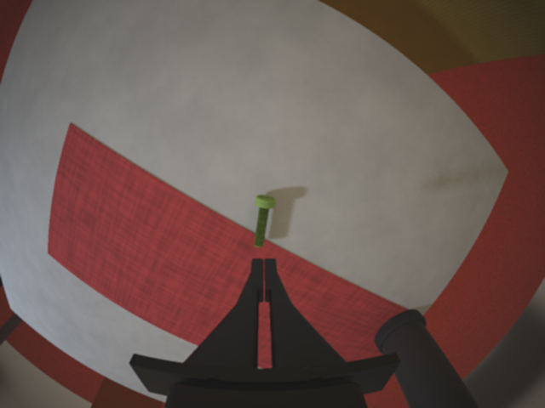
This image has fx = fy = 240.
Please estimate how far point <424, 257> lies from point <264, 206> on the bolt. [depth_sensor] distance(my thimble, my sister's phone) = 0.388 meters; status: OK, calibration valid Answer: Around 0.231 meters, point to point.
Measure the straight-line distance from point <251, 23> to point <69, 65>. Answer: They're about 0.219 meters apart.
